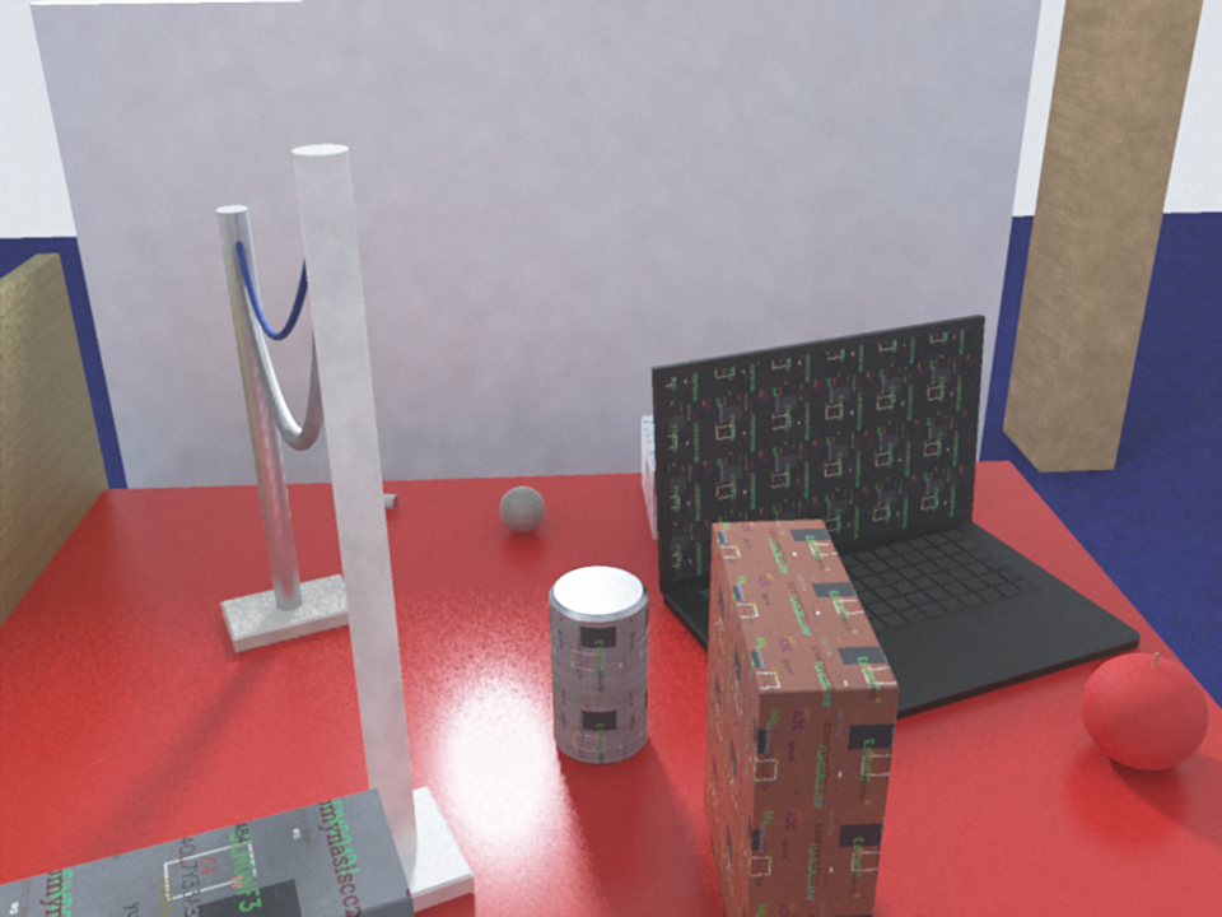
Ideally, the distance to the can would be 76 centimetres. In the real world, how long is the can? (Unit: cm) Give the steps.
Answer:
Distance ≈ 79.1 cm
Opposite edges: (598, 567), (598, 764)
Span in pixels = 764 − 567 = 197 px
Focal length ≈ 1170 px
Actual span = distance × span in pixels ÷ focal length = 79.1 × 197 ÷ 1170 = 13.3 cm
